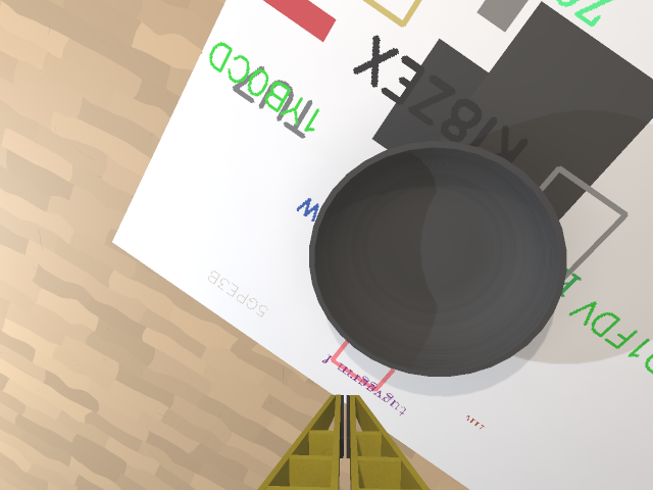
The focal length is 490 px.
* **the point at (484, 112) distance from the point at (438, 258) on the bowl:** 8 cm
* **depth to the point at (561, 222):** 25 cm
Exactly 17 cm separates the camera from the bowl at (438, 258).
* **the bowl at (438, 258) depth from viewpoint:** 17 cm
